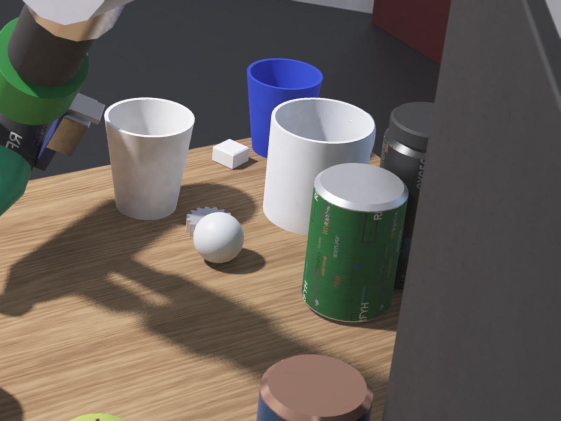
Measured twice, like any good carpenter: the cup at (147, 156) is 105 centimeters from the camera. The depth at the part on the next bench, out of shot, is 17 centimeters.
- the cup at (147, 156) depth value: 105 centimeters
